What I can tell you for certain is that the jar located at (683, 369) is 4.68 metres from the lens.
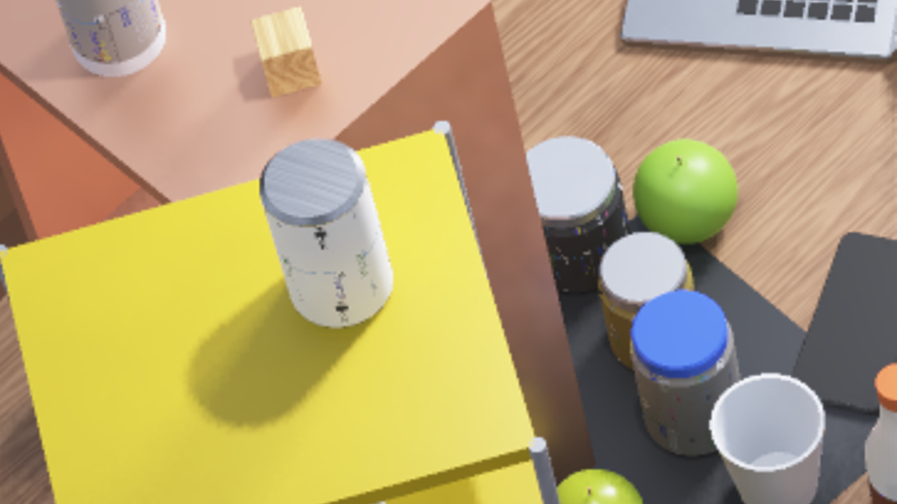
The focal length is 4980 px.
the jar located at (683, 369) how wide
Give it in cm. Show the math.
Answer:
Depth = 468.0 cm (your figure)
Edge pixels: (639, 382), (733, 363)
Size in the image = √((733 - 639)² + (382 - 363)²) = 96 px
True size = depth · size in the image / focal length = 468.0 · 96 / 4980 = 9.0 cm
